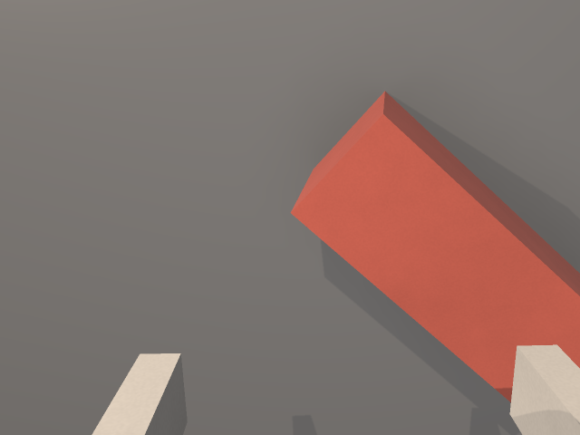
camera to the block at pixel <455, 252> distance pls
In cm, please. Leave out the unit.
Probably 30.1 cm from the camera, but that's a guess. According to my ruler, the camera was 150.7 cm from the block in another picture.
17.8

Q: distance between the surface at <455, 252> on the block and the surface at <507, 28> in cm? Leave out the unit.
9.7

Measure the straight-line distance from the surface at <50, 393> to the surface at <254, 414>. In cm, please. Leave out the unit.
13

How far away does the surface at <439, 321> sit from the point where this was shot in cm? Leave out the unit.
18.9

